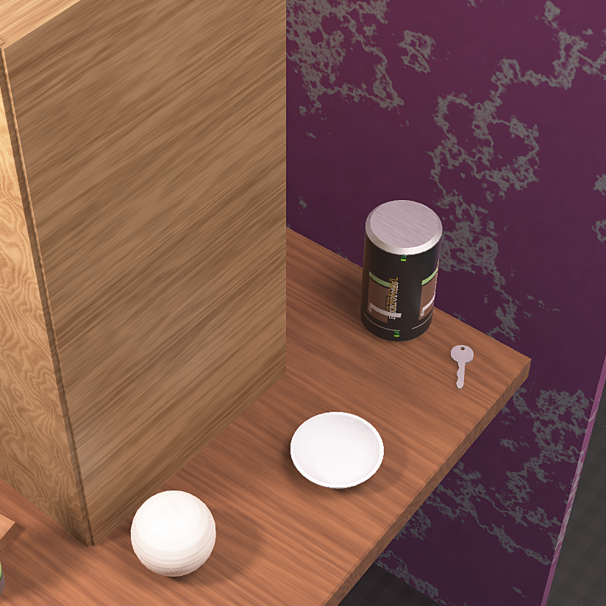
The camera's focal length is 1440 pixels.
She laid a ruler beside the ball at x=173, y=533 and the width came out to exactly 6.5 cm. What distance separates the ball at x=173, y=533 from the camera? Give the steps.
Physical size = 6.5 cm (from the question)
Endpoints: (131, 533), (215, 533)
Size in pixels = 215 − 131 = 84 px
Depth = focal length × physical size ÷ size in pixels = 1440 × 6.5 ÷ 84 = 111.4 cm
